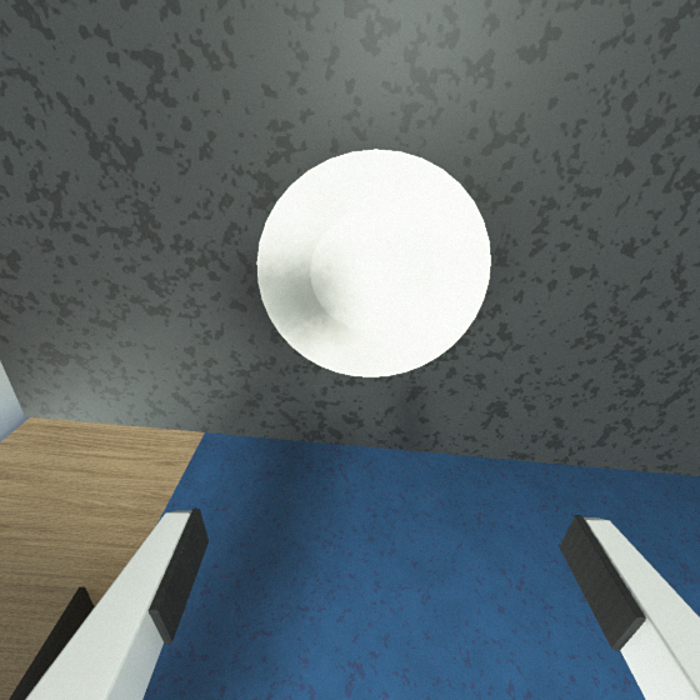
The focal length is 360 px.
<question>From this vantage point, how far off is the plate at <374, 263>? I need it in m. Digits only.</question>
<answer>0.231</answer>
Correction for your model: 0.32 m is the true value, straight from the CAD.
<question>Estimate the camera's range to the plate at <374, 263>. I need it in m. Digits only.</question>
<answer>0.32</answer>
